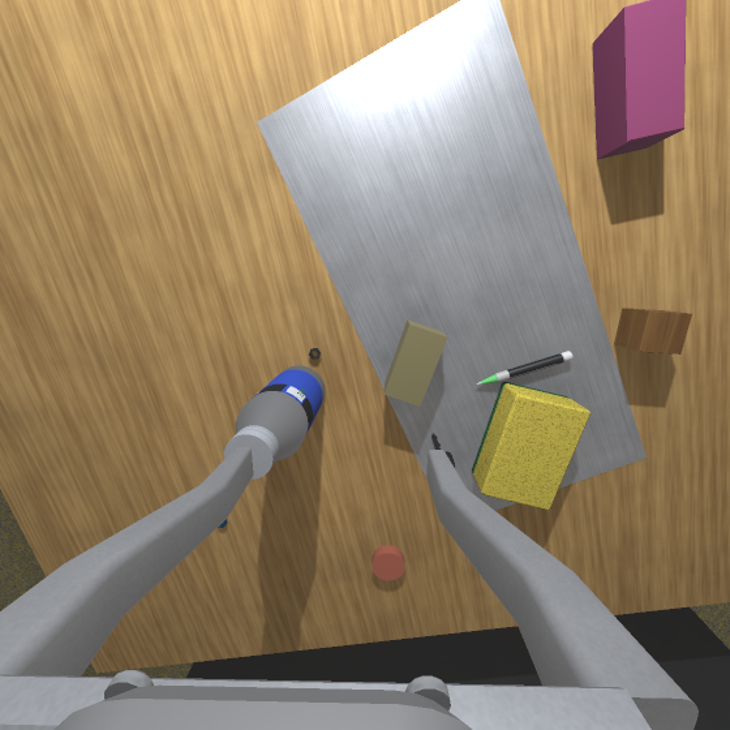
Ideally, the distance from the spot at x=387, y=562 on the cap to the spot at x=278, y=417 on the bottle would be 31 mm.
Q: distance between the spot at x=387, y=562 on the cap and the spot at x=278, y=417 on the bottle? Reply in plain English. Going straight from the spot at x=387, y=562 on the cap to the spot at x=278, y=417 on the bottle covers 232 mm.
